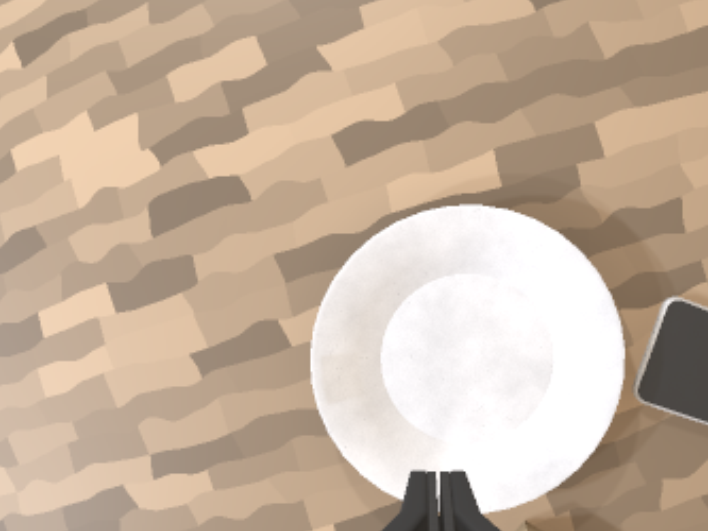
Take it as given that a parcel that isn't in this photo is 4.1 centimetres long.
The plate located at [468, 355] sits 40.8 centimetres from the camera.
